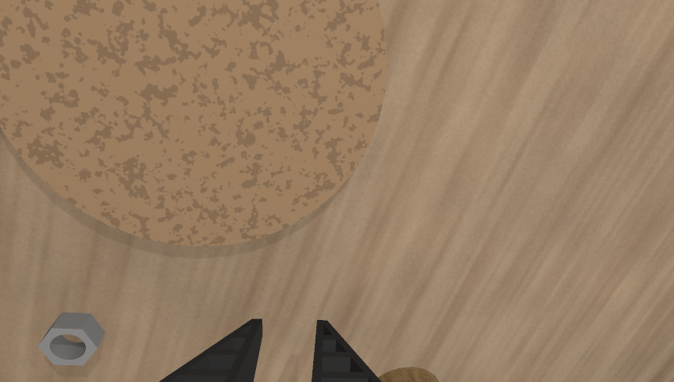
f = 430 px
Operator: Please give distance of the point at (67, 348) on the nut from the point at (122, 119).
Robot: 0.071 metres
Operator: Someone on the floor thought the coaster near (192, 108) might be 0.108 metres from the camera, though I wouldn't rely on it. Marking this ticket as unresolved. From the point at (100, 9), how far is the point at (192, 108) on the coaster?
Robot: 0.027 metres
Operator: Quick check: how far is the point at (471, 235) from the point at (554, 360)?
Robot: 0.071 metres
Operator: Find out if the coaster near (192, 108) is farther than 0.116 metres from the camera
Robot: No
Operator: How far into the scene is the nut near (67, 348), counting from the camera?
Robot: 0.122 metres
